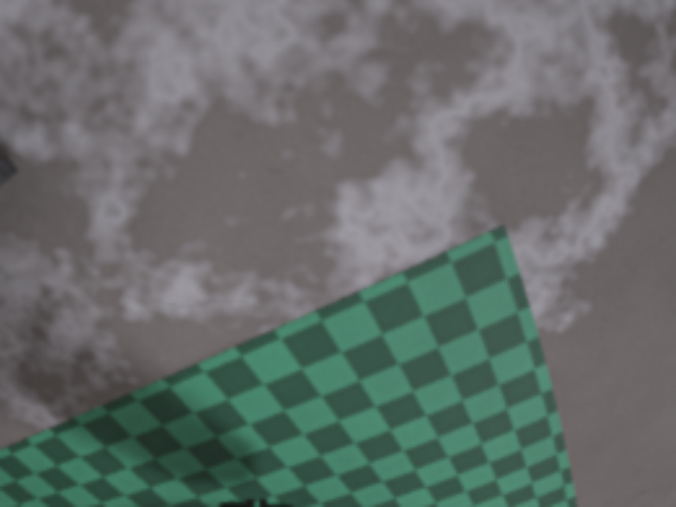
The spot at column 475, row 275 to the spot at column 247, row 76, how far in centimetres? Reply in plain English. The spot at column 475, row 275 and the spot at column 247, row 76 are 5.6 centimeters apart.
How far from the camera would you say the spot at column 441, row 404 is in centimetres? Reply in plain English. The depth at the spot at column 441, row 404 is 12.1 centimeters.
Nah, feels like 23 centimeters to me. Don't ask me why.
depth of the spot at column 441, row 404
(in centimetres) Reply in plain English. In camera coordinates, the spot at column 441, row 404 has a depth of 12.1 centimeters.
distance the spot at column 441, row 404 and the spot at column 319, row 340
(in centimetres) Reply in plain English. In the real scene, the spot at column 441, row 404 and the spot at column 319, row 340 are separated by 3.5 centimeters, point to point.
